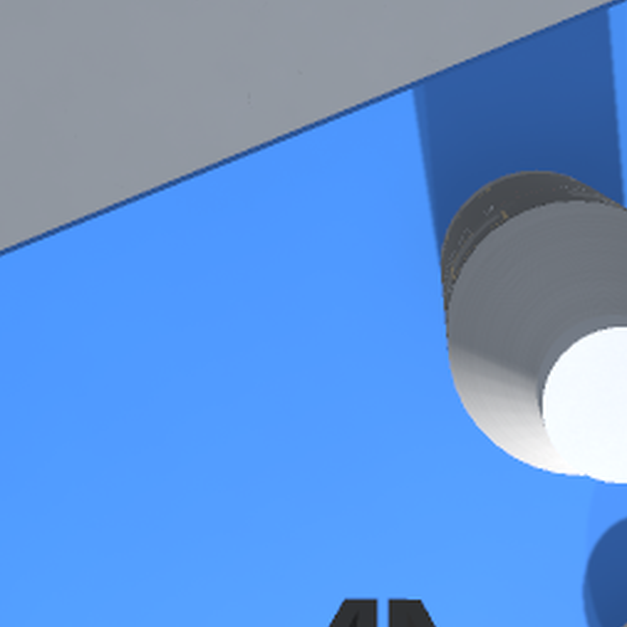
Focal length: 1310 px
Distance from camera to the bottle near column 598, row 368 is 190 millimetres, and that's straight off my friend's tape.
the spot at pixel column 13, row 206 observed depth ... 1049 millimetres
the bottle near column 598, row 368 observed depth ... 190 millimetres
